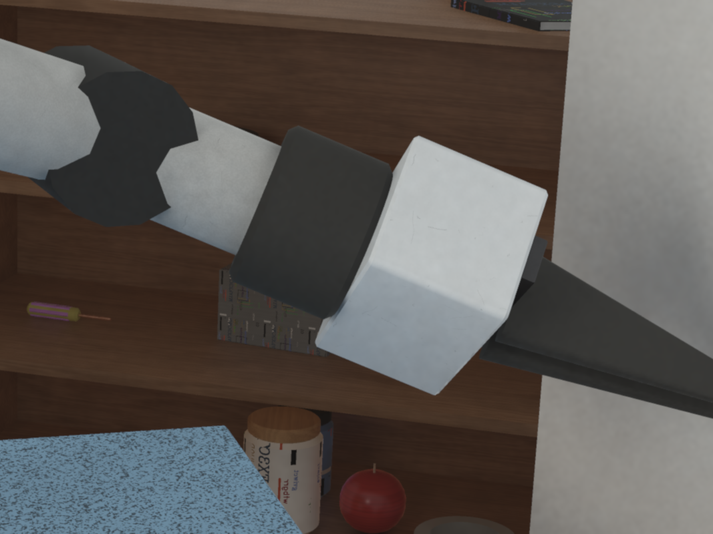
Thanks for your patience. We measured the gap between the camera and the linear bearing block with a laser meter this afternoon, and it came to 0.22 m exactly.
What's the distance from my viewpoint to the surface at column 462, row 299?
about 0.67 m
